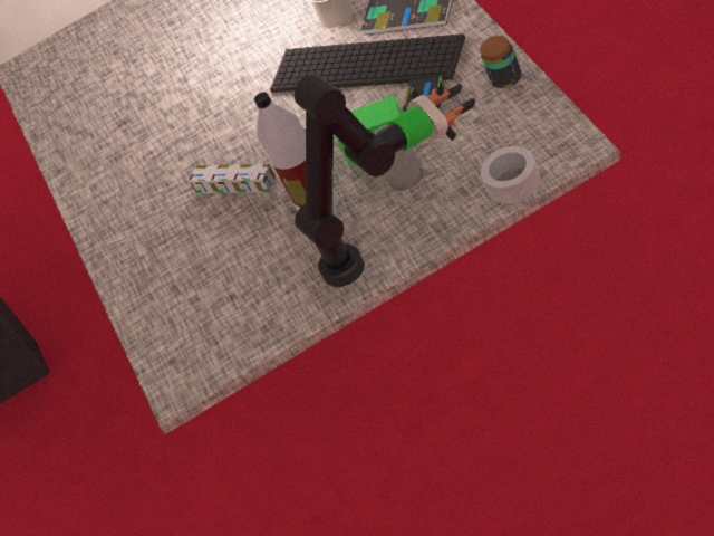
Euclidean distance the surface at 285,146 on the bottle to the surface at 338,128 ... 0.23m.
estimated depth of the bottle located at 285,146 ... 3.1m.
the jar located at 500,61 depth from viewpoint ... 3.25m.
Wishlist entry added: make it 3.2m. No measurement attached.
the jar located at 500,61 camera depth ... 3.25m.
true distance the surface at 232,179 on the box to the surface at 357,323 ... 0.68m.
